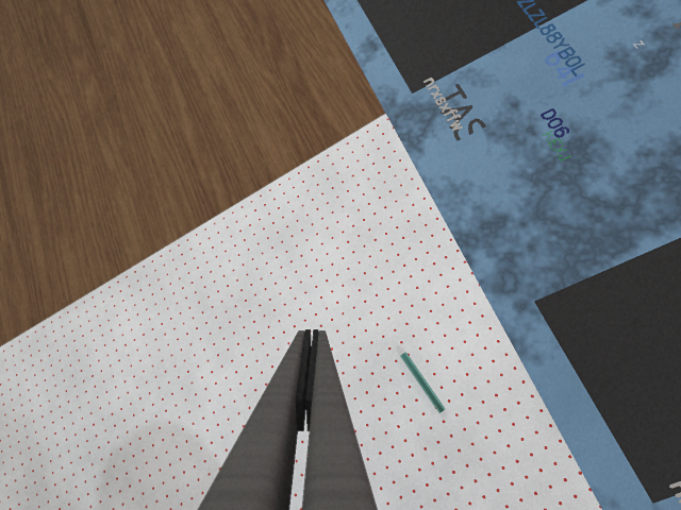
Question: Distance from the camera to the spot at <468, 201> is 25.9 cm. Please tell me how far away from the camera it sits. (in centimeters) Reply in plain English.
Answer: The camera is separated from the spot at <468, 201> by 25.9 cm.

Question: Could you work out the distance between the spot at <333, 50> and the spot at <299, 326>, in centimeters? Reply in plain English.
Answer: A straight line from the spot at <333, 50> to the spot at <299, 326> would be 102.7 cm long.

